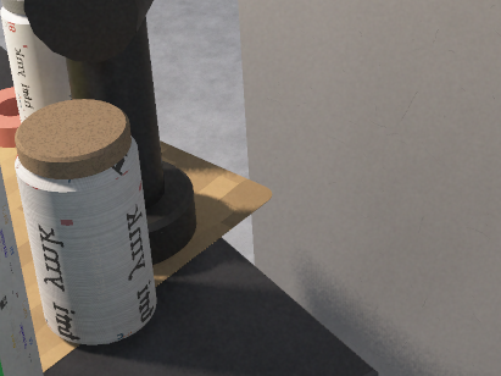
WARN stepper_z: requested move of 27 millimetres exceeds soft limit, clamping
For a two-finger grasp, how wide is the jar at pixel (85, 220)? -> 71 millimetres
